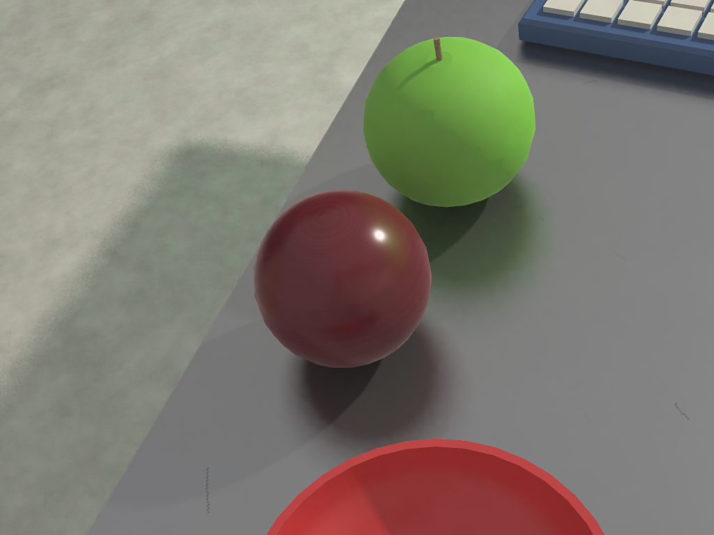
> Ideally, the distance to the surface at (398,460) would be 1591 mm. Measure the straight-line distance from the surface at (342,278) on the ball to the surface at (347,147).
147 mm.
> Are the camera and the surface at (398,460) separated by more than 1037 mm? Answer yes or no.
No.
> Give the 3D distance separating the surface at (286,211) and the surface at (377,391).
77 mm.
